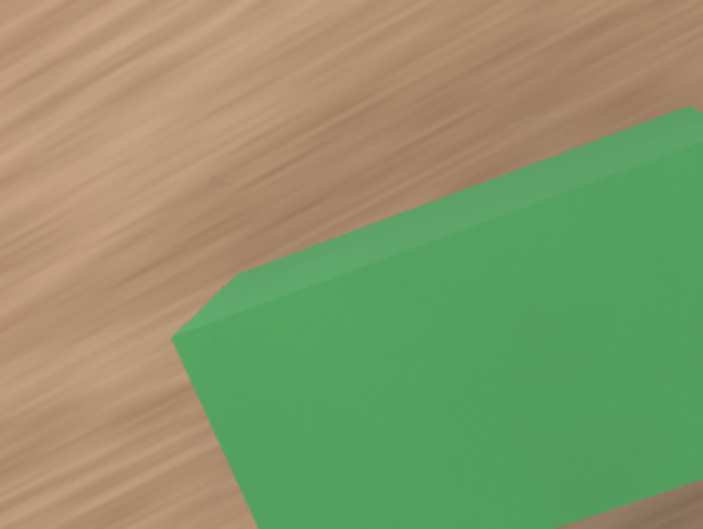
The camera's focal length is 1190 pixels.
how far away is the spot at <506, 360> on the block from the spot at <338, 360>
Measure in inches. 1 inch
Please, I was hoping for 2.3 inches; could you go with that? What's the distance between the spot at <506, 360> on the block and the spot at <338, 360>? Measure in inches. 1 inch
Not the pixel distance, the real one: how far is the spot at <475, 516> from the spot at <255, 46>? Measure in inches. 3.5 inches
